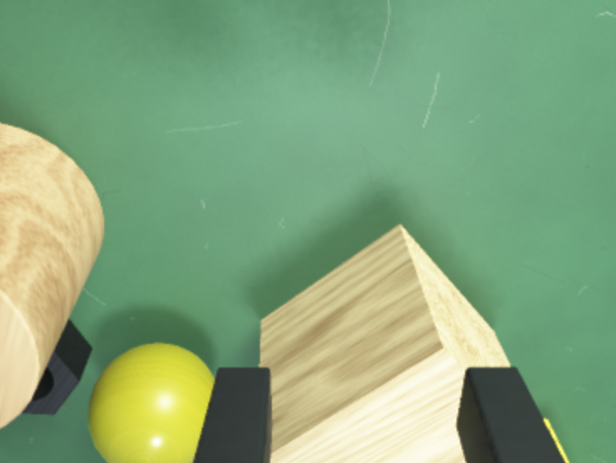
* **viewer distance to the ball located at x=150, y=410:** 19 cm
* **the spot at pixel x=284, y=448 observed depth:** 16 cm
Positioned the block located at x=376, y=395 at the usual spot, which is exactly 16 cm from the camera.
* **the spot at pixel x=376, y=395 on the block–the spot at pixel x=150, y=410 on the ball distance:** 8 cm
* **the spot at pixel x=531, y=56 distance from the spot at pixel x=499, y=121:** 2 cm
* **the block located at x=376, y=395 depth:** 16 cm
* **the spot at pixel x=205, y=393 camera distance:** 20 cm
